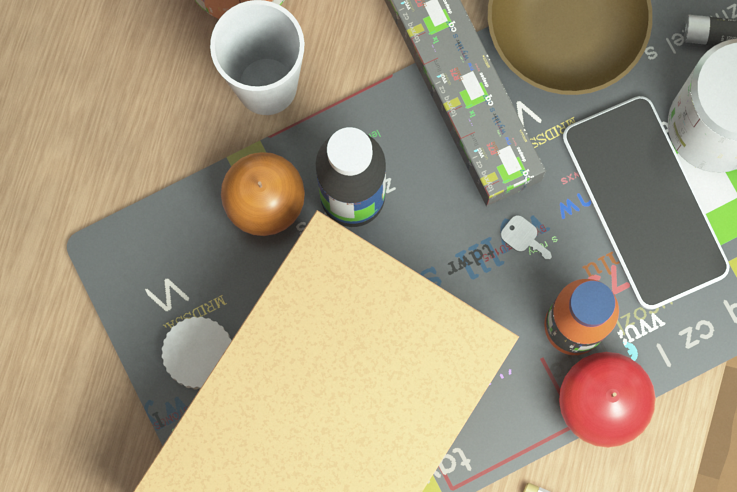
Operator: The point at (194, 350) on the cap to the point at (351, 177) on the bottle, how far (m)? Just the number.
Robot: 0.2
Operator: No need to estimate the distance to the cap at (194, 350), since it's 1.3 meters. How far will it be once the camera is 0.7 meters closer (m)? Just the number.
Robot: 0.6
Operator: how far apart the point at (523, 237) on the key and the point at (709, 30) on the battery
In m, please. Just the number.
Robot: 0.21
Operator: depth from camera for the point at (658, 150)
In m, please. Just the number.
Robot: 1.33
